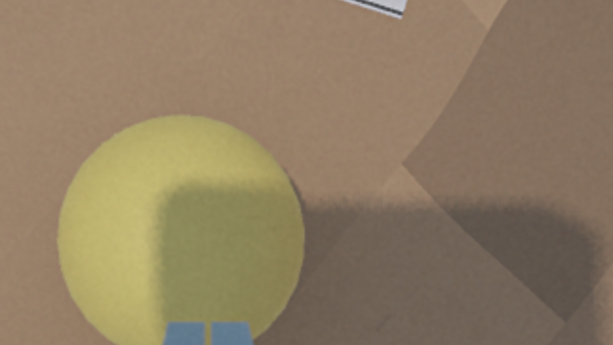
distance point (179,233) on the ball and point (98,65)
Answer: 56 mm
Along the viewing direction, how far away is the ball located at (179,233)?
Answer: 119 mm
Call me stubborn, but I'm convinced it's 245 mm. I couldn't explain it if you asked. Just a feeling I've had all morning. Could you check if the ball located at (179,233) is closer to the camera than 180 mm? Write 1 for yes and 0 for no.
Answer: 1
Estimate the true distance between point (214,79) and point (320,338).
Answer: 53 mm
